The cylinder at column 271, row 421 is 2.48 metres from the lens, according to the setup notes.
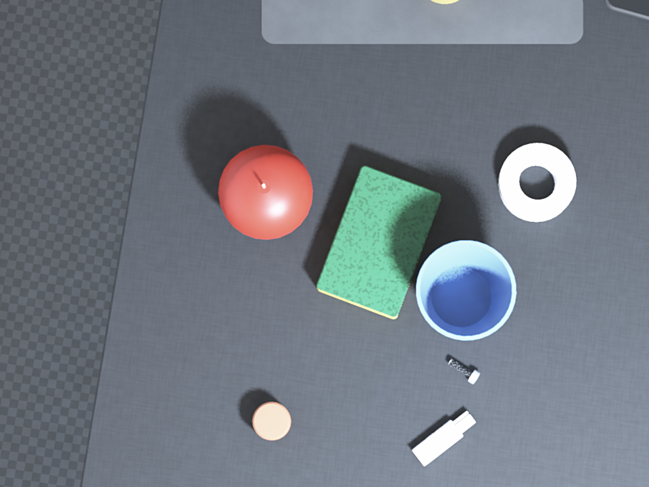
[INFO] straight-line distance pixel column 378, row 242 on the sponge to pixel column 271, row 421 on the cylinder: 0.24 metres
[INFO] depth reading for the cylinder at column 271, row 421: 2.48 metres
